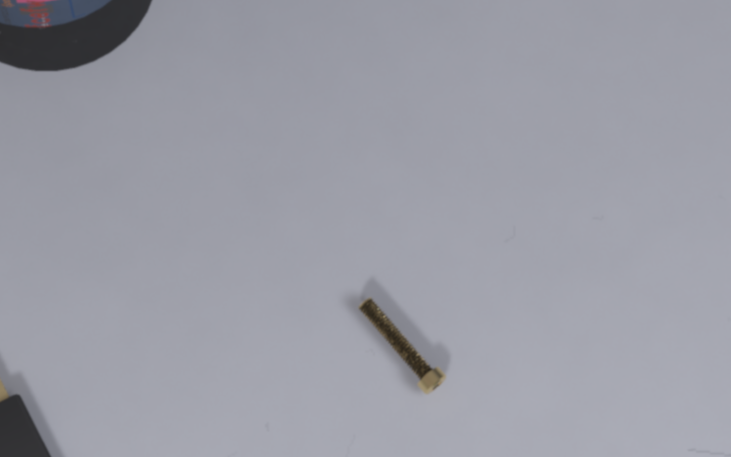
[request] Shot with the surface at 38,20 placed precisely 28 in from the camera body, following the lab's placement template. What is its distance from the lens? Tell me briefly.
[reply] The surface at 38,20 has a depth from the camera of 28 in.
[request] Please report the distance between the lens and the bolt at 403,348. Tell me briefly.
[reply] The distance between the lens and the bolt at 403,348 is 28.5 in.
